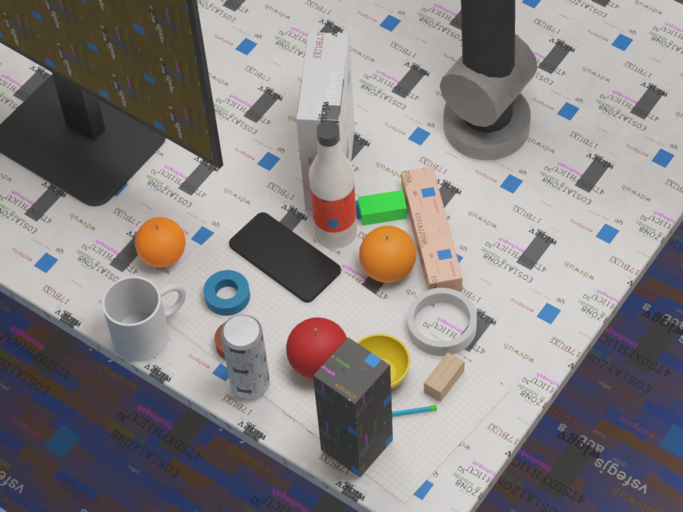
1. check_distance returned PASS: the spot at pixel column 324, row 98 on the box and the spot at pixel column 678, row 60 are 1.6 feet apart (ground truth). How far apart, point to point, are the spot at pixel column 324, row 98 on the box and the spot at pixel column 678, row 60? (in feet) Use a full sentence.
Taking depth into account, the spot at pixel column 324, row 98 on the box and the spot at pixel column 678, row 60 are 1.6 feet apart.
